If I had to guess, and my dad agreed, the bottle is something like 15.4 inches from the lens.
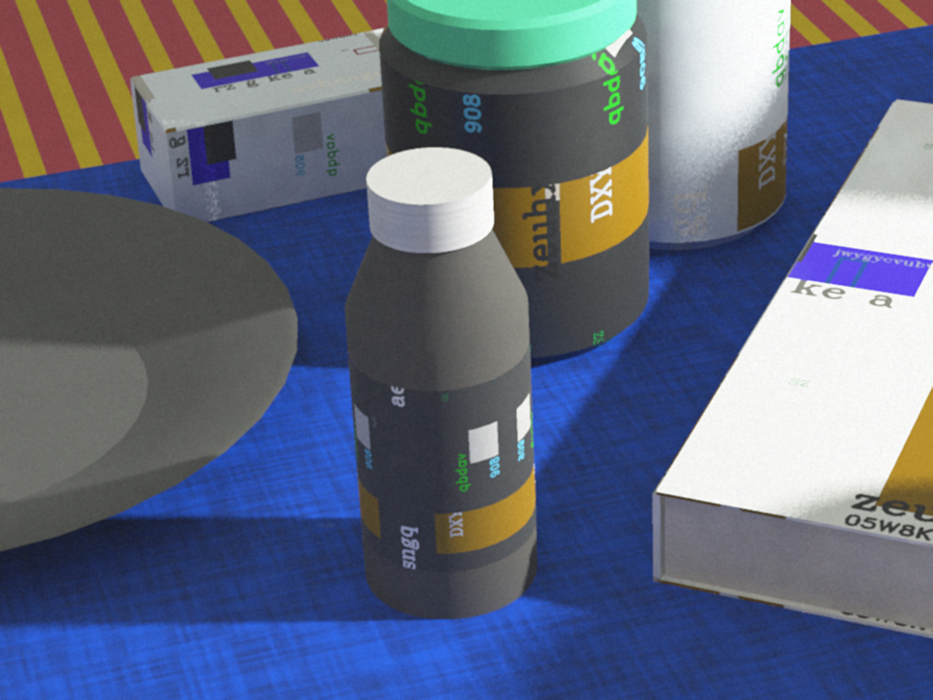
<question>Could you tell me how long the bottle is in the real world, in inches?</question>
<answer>4.8</answer>
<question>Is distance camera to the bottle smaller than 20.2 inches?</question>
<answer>no</answer>
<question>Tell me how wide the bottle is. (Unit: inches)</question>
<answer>1.8</answer>
